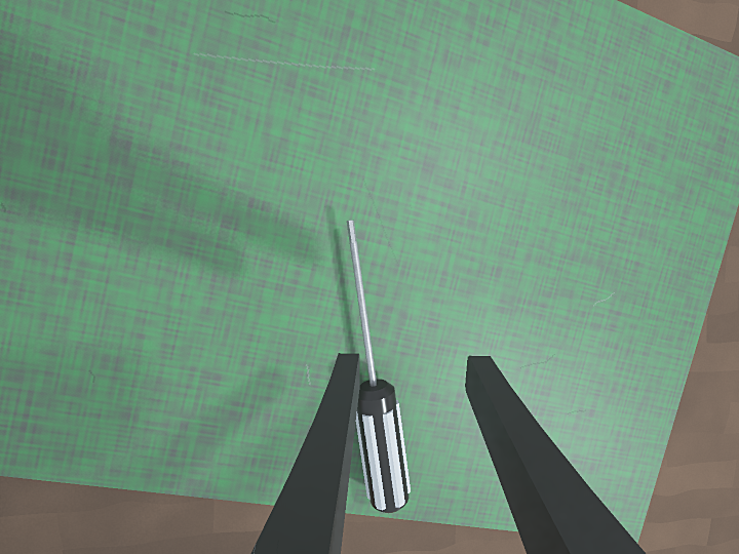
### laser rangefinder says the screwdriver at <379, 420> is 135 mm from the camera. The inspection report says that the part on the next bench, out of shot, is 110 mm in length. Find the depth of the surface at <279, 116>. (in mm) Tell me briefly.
Depth: 136 mm.

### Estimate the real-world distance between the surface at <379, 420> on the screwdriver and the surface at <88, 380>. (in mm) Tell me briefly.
116 mm

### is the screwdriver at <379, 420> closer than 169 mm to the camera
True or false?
True.

